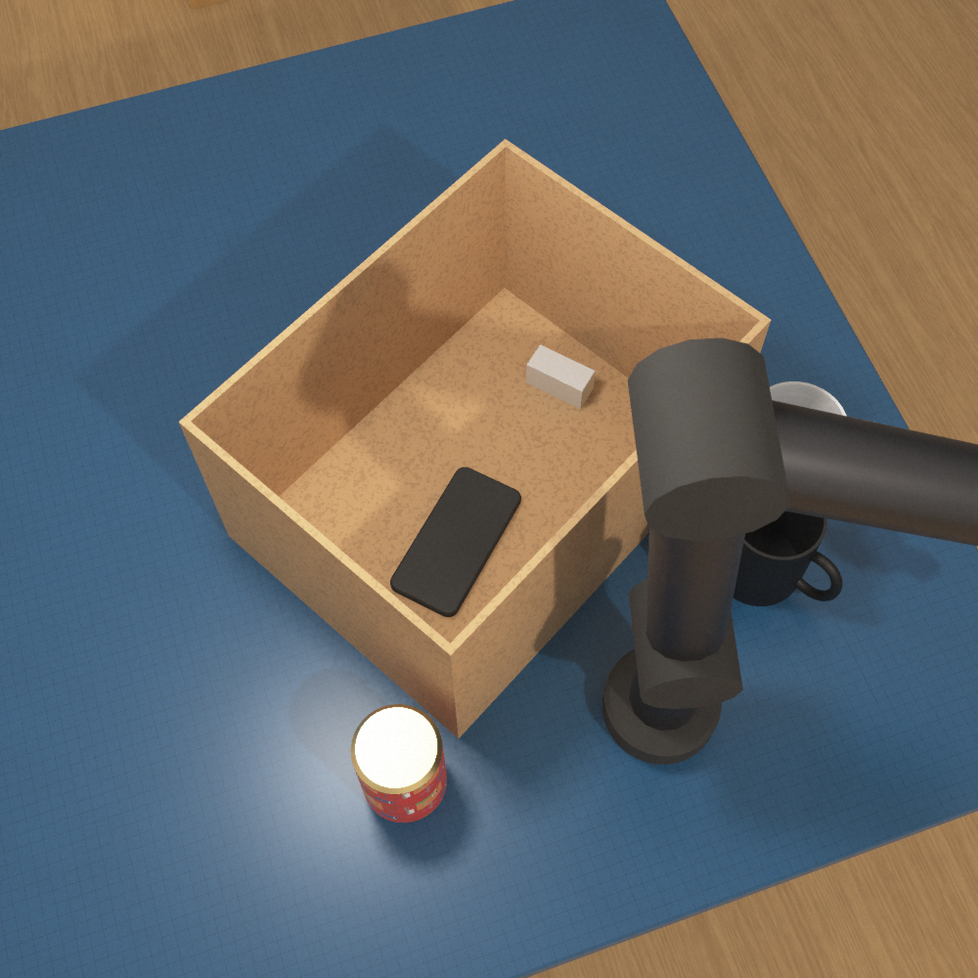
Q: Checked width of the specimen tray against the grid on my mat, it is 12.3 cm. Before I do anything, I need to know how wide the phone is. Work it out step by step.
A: Depth ≈ 122.4 cm
Opposite edges: (425, 523), (487, 559)
Span in pixels = sqrt((487 - 425)^2 + (559 - 523)^2) = 72 px
Focal length ≈ 1290 px
Real span = depth * span in pixels / focal length = 122.4 * 72 / 1290 = 6.8 cm
